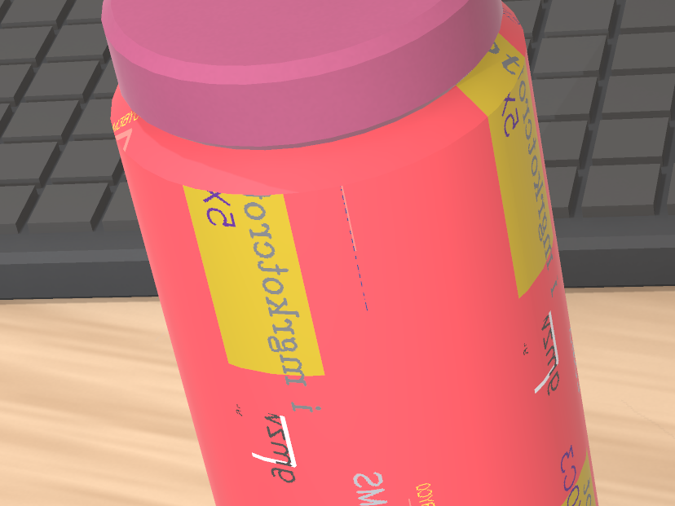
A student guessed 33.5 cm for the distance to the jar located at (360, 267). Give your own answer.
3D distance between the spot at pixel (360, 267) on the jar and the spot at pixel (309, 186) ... 1.7 cm.
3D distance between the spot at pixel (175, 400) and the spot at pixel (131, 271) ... 4.2 cm.
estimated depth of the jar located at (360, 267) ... 38.5 cm.
